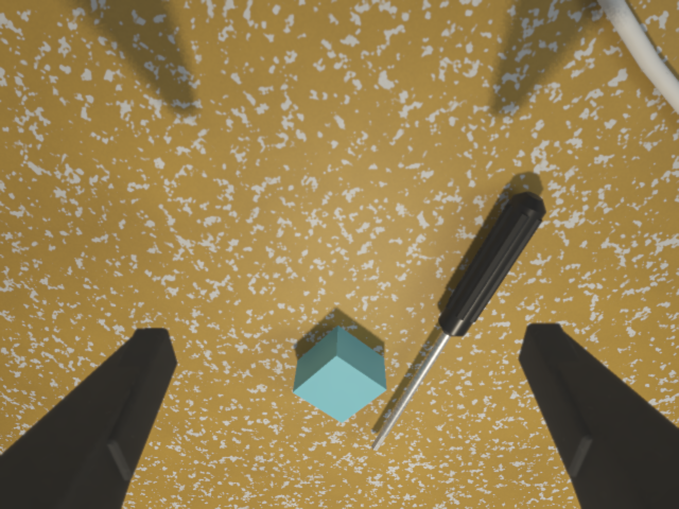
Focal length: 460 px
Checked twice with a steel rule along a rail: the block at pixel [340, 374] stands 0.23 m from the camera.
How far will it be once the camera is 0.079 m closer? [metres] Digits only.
0.151
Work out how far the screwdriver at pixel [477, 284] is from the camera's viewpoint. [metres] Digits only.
0.209
